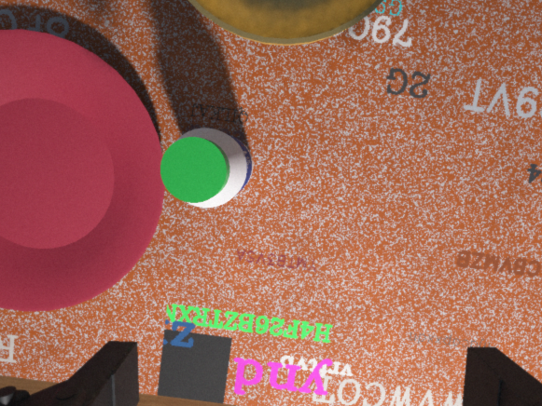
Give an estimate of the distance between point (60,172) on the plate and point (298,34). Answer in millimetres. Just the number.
188
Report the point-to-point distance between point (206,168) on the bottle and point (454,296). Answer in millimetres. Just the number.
215
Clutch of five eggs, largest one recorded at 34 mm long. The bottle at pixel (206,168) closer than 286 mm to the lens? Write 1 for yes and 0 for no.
1
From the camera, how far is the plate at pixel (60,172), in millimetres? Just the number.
271
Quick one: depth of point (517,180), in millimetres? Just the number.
271
